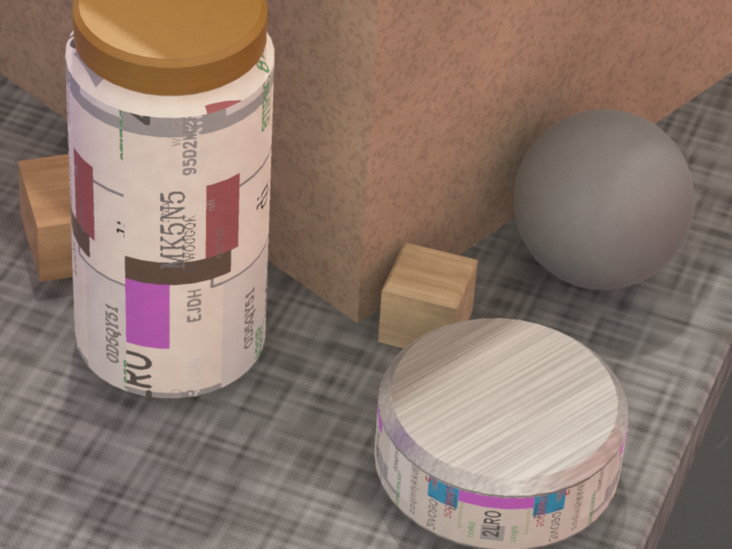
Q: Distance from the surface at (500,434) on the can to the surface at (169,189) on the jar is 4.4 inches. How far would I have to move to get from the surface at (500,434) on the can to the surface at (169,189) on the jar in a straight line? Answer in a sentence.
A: Going straight from the surface at (500,434) on the can to the surface at (169,189) on the jar covers 4.4 inches.
